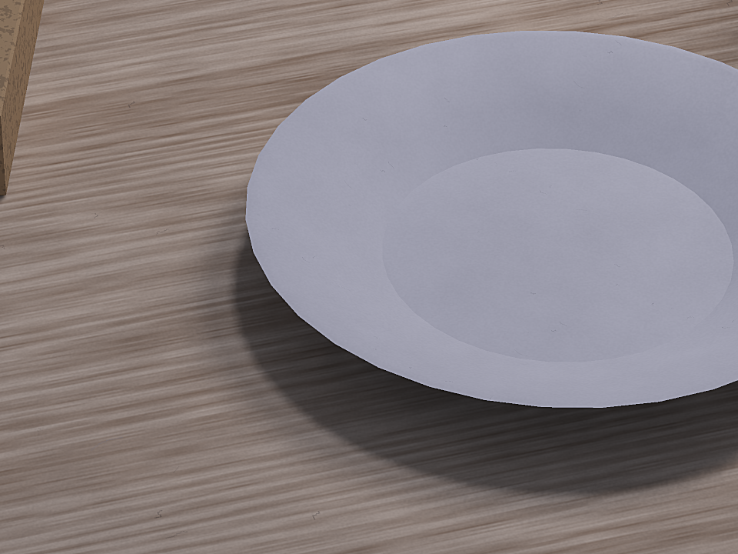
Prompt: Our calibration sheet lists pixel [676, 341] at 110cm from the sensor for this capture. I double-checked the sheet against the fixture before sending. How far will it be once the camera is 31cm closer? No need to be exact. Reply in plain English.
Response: That would be 79cm.

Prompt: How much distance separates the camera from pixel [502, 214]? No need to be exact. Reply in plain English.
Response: Pixel [502, 214] has a depth from the camera of 115cm.

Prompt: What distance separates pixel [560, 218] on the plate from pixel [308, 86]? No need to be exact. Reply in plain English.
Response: The vector from pixel [560, 218] on the plate to pixel [308, 86] has a length of 12cm.

